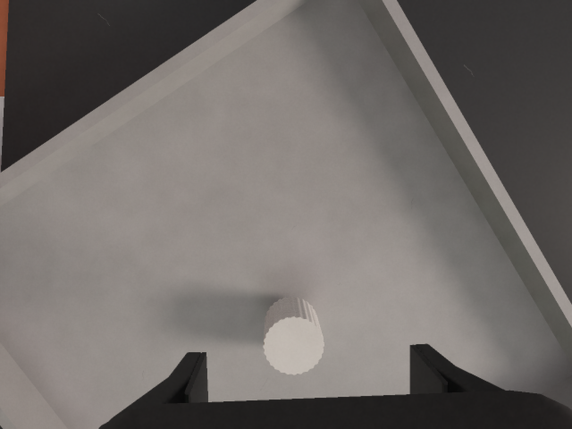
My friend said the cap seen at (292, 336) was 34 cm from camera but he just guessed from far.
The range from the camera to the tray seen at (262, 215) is 22.2 cm.
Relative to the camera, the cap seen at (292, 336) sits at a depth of 19.9 cm.
